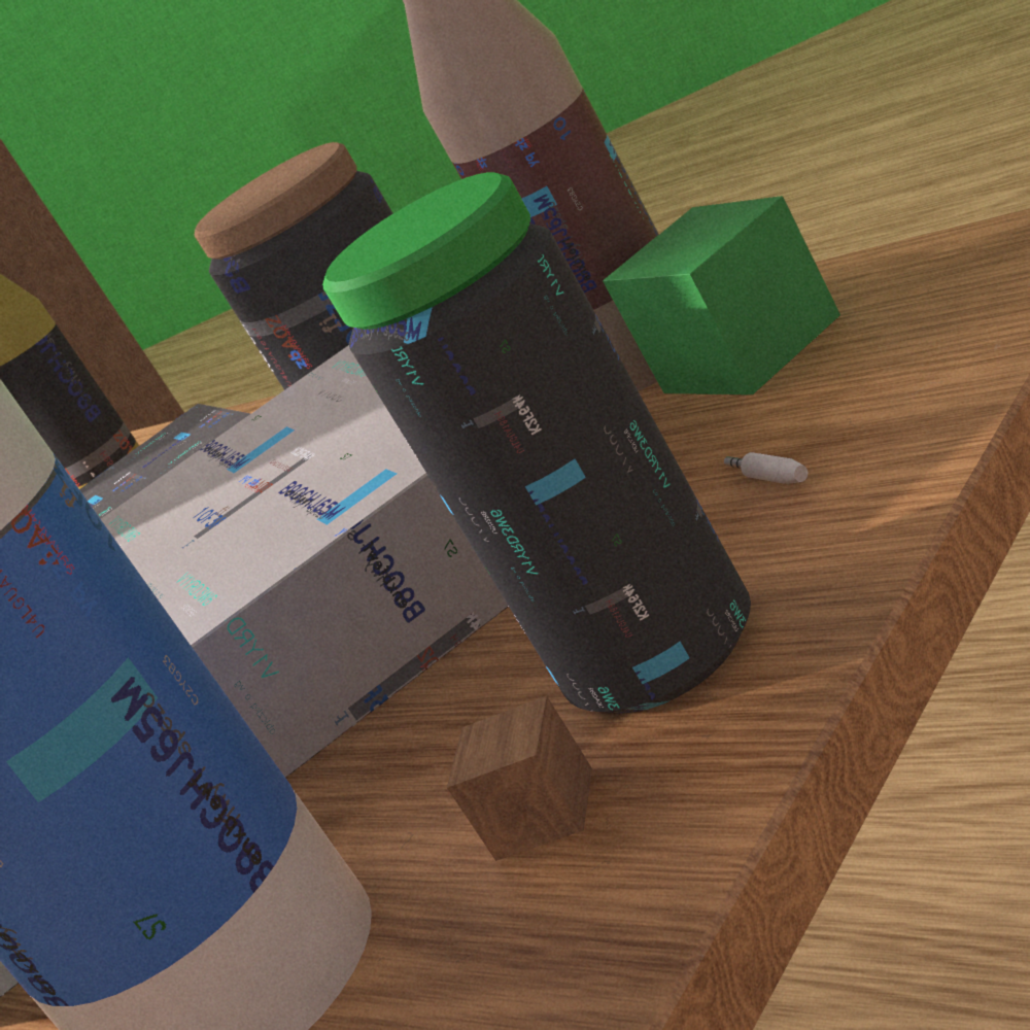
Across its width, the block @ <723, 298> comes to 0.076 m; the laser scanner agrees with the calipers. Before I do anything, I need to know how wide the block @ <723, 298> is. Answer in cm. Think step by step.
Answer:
Real span: about 7.6 cm (given)
No estimate is needed, so the answer is 7.6 cm.
